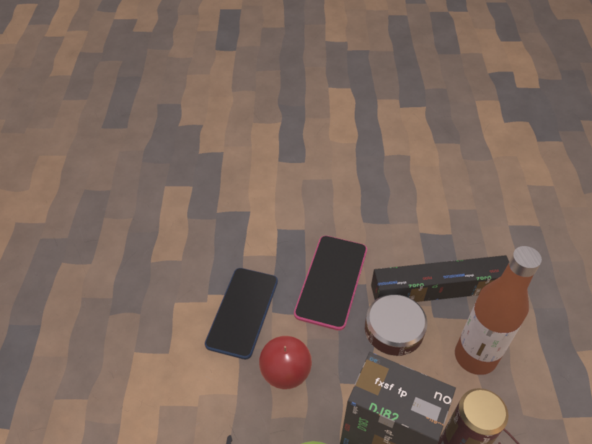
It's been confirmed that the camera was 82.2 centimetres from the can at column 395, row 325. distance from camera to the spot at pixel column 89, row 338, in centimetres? 84.5
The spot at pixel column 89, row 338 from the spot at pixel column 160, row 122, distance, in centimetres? 46.9
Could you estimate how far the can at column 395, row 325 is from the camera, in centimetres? 82.2
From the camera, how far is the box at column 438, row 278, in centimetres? 86.1
